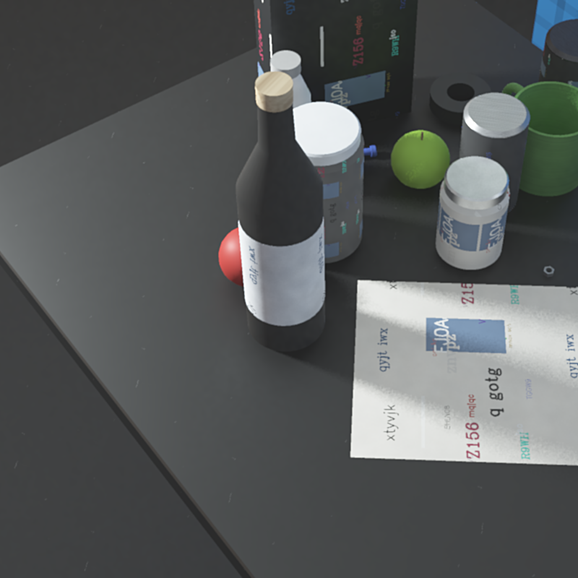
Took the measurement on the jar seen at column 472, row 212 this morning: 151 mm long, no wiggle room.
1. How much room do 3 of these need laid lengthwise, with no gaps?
453 mm
